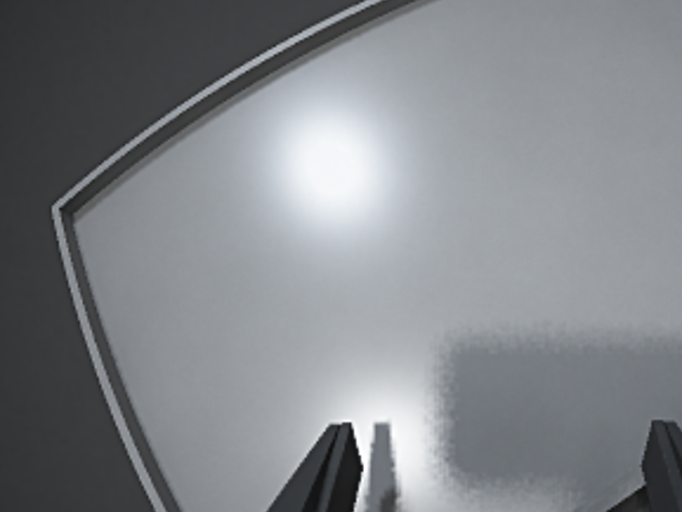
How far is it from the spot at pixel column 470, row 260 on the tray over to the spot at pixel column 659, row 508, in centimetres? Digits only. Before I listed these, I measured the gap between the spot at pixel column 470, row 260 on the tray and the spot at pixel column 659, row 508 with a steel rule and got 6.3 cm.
6.3
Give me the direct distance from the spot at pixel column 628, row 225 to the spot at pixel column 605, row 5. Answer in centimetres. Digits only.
6.9
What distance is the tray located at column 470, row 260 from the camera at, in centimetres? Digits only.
11
